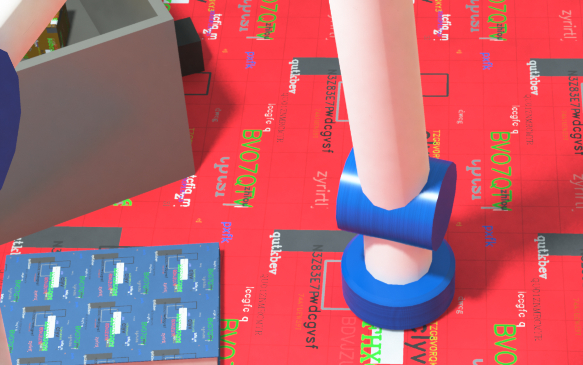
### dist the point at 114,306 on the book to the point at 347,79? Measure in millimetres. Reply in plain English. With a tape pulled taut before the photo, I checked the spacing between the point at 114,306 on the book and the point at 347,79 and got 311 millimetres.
311 millimetres

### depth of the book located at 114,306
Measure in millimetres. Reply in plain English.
The camera is 1257 millimetres from the book located at 114,306.

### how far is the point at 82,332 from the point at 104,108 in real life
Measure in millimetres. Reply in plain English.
Straight line: 178 millimetres.

